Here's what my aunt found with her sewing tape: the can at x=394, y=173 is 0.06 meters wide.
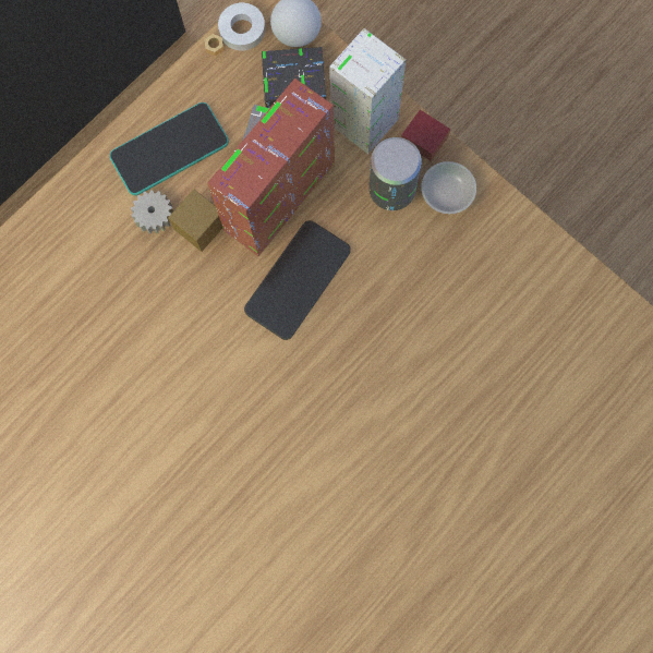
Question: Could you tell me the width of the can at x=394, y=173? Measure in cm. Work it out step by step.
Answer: True span: about 6.0 cm (from the question)
There's nothing to calculate: the width is 6.0 cm.
